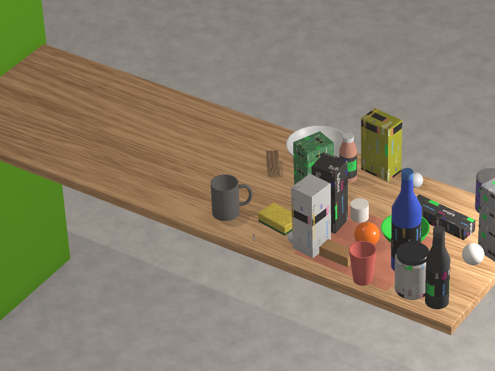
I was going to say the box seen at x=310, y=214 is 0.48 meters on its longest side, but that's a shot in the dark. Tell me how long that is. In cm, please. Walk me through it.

Depth ~ 513.7 cm
Edge pixels: (310, 174), (312, 258)
Size in pixels = sqrt((312 - 310)**2 + (258 - 174)**2) = 84 px
Focal length ~ 1990 px
Physical size = depth * size in pixels / focal length = 513.7 * 84 / 1990 = 21.7 cm
